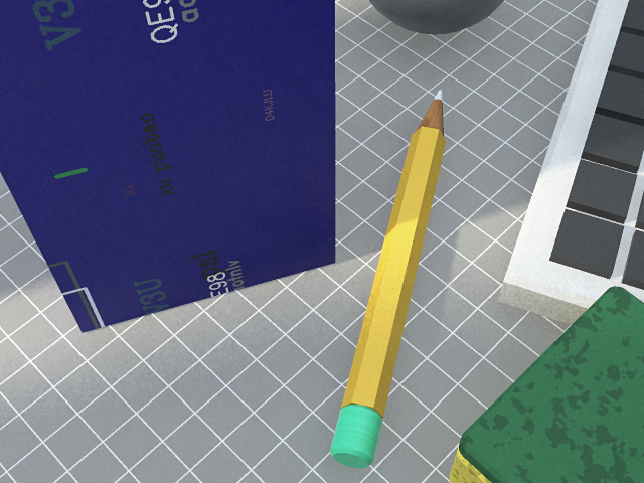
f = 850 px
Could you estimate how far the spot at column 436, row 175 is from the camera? 0.253 m
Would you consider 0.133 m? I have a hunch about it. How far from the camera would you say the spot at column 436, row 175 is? 0.253 m
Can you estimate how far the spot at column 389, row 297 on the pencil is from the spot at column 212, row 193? 0.056 m
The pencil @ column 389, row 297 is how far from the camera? 0.225 m
